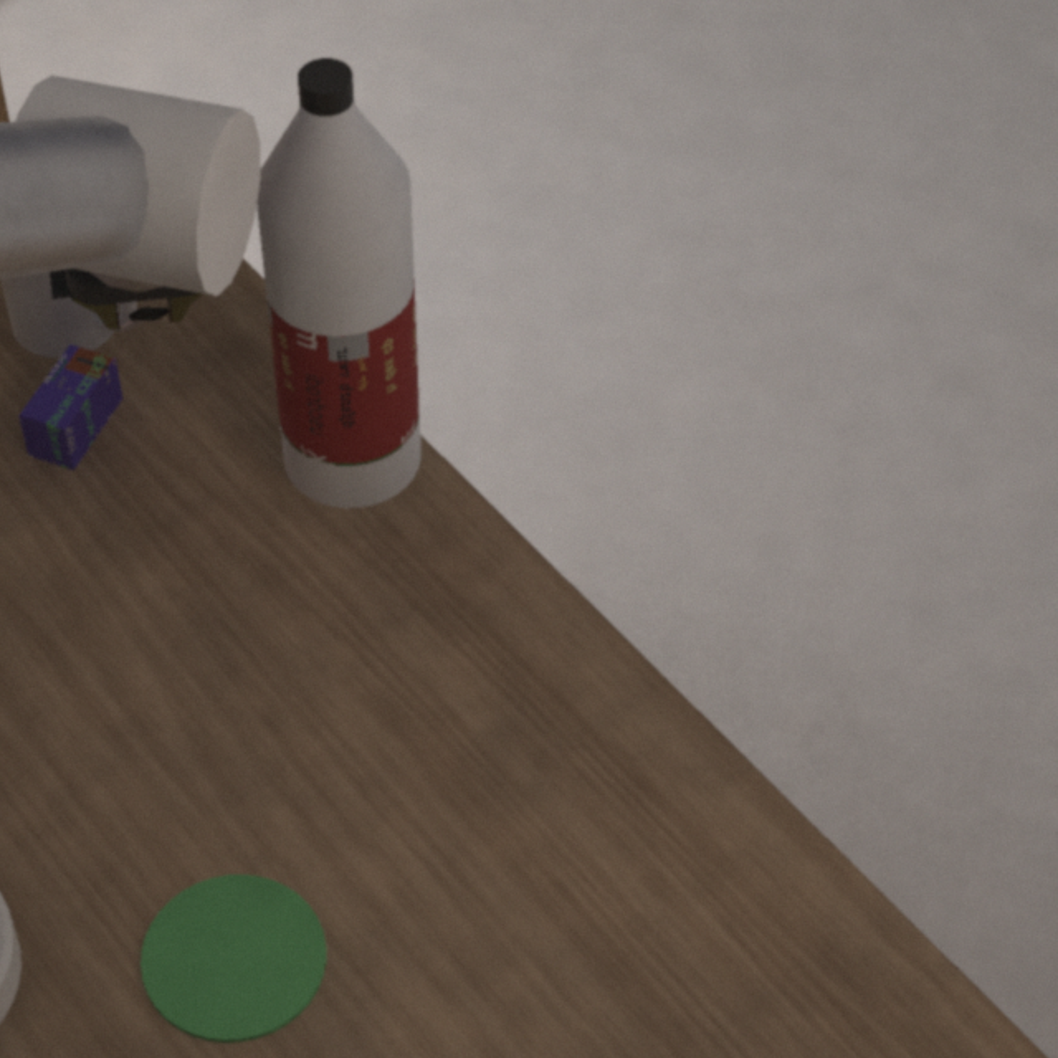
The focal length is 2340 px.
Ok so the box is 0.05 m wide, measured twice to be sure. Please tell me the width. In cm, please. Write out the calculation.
True span ≈ 5.0 cm (your figure)
There's nothing to calculate: the width is 5.0 cm.
